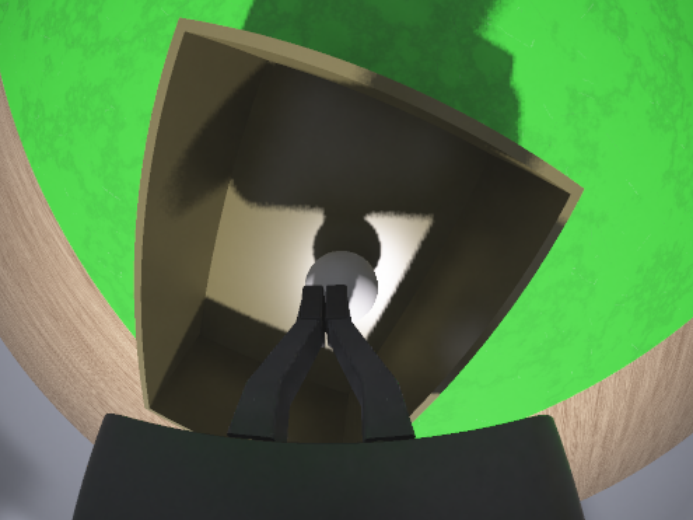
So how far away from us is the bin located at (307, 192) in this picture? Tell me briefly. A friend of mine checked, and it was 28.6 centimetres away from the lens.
It's 28.6 centimetres away.

